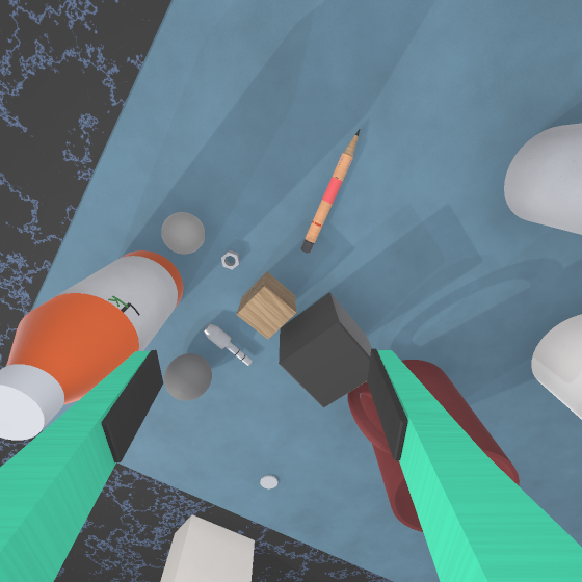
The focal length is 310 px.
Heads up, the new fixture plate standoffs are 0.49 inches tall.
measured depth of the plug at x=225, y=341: 11 inches
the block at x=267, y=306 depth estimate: 9 inches
